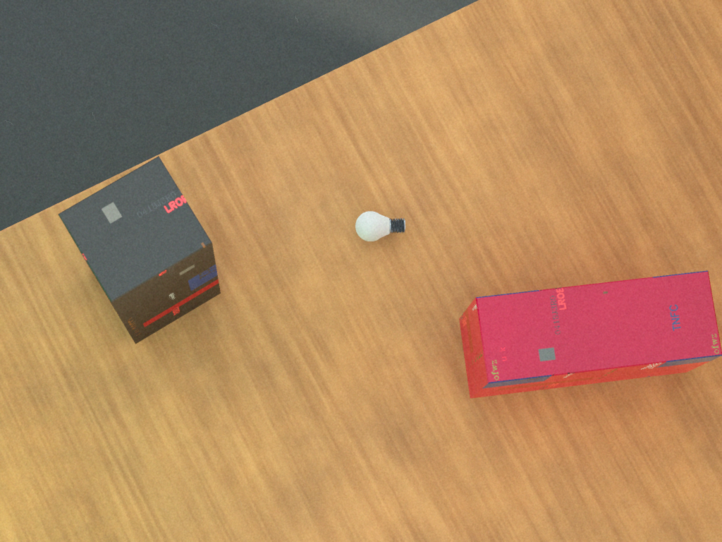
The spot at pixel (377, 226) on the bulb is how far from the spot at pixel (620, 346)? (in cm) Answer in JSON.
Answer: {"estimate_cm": 21}
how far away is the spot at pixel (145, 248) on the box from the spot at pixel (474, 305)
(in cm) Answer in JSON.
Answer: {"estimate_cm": 24}
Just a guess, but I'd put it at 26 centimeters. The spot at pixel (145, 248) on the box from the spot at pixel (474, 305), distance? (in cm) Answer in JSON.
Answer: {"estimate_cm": 24}
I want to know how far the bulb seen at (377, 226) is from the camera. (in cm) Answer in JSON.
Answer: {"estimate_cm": 116}
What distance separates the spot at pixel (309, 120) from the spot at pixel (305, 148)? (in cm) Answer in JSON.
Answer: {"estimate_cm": 2}
